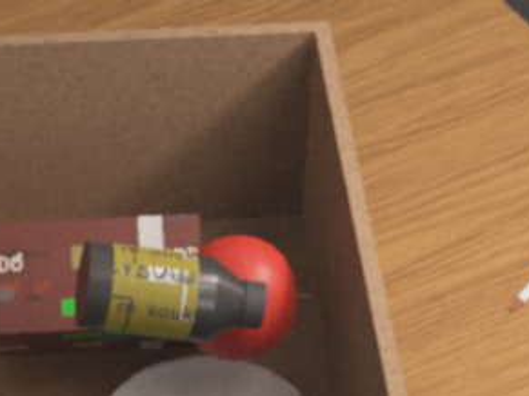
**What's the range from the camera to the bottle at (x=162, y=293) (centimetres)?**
148 centimetres

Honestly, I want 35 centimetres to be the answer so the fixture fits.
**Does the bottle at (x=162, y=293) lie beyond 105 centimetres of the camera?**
yes

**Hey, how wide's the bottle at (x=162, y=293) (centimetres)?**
5 centimetres

